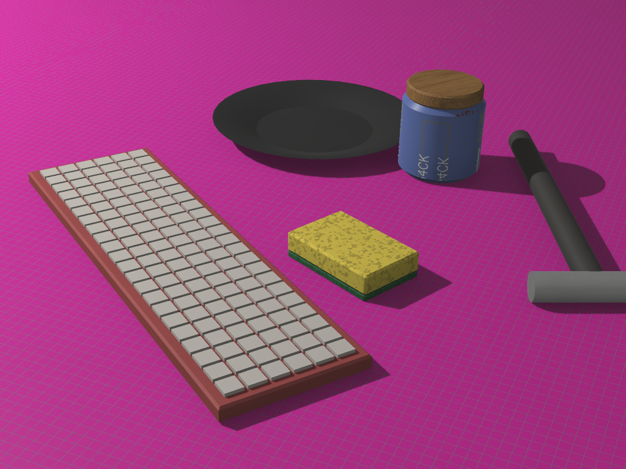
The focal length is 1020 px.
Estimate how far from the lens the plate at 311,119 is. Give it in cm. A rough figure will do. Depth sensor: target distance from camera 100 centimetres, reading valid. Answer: 100
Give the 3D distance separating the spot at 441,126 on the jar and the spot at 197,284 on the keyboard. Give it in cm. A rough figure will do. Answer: 27
